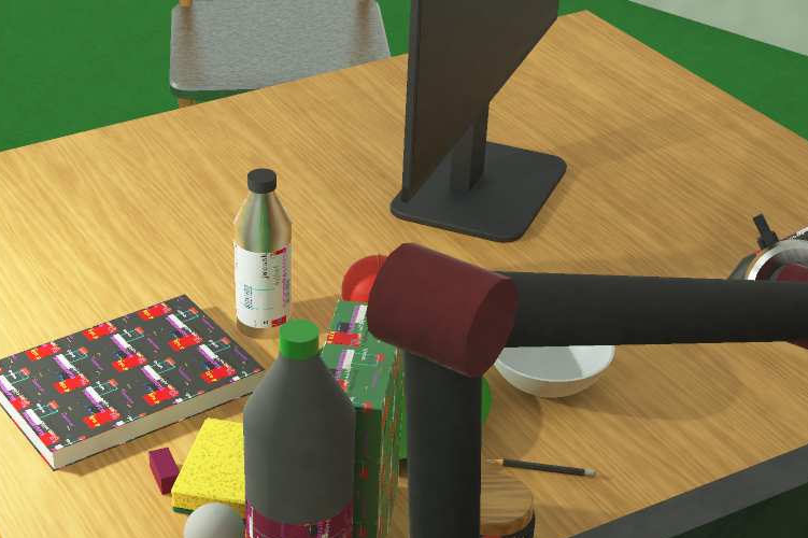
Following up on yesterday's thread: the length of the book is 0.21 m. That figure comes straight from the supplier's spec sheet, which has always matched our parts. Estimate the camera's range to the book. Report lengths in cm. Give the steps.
True span = 21.0 cm (as stated)
Edges: (13, 420), (228, 336)
Span in pixels = sqrt((228 - 13)^2 + (420 - 336)^2) = 231 px
Focal length: about 1530 px
Distance from the camera = focal length * true span / span in pixels = 1530 * 21.0 / 231 = 139.1 cm
